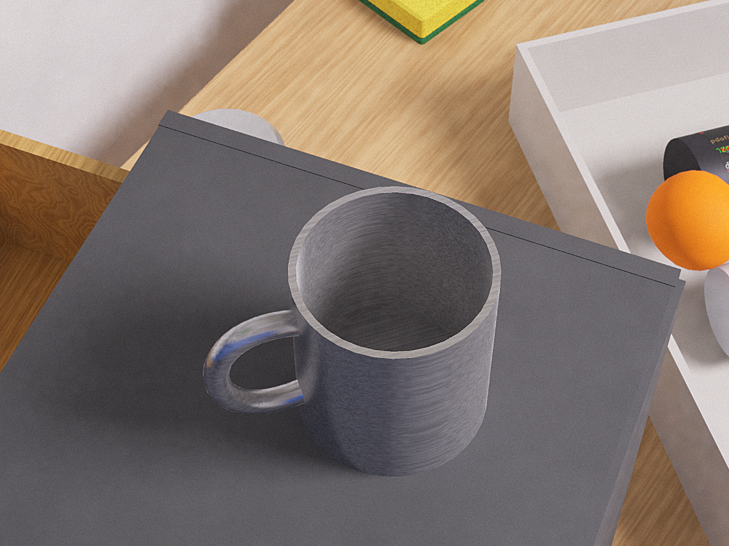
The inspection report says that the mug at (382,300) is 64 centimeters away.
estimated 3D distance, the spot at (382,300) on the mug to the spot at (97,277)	13 centimeters.
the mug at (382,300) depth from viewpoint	64 centimeters.
